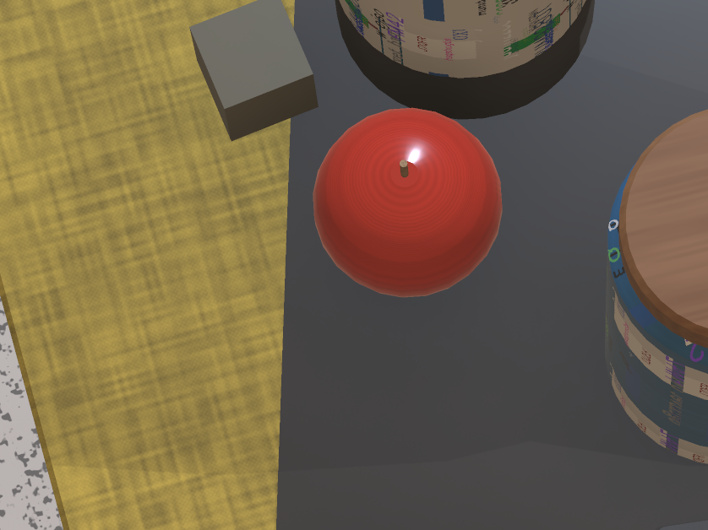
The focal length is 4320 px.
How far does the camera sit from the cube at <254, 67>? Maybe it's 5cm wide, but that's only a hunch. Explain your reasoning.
True span ≈ 3.3 cm
Endpoints: (207, 85), (301, 48)
Apparent span = sqrt((301 - 207)^2 + (85 - 48)^2) = 101 px
Distance = focal length * true span / apparent span = 4320 * 3.3 / 101 = 141.1 cm
